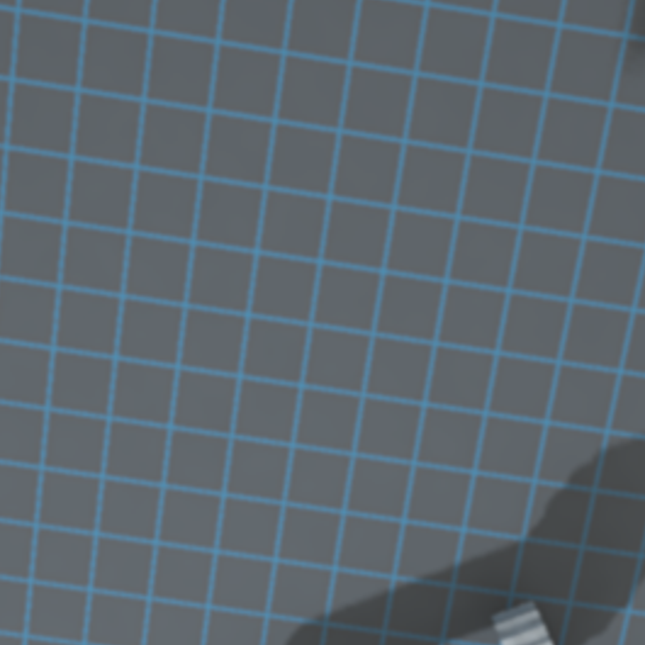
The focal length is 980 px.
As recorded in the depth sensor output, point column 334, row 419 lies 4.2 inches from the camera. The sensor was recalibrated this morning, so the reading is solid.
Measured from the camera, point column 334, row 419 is 4.2 inches away.
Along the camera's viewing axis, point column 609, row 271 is 4.1 inches out.
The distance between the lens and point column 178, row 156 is 4.1 inches.
